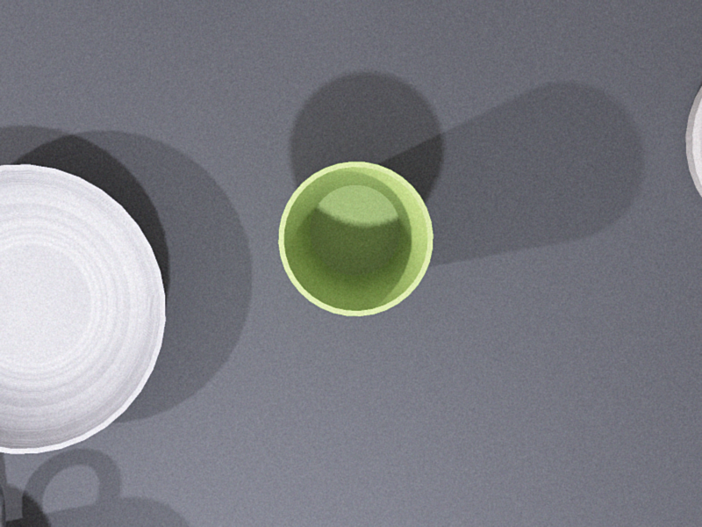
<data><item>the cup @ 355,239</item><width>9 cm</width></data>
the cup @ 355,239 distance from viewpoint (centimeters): 140
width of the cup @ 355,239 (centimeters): 9
